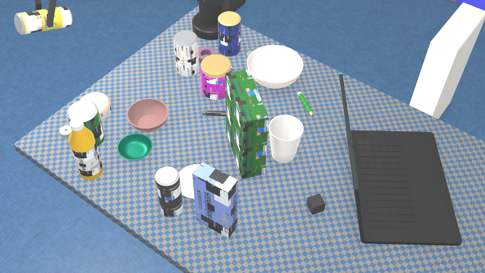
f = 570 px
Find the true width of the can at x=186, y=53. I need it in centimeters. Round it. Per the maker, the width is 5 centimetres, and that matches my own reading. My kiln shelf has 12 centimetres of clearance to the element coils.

5

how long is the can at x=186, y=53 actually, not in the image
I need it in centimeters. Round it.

10

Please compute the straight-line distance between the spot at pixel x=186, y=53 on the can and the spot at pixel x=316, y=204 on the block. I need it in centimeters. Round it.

44

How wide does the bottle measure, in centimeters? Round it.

4

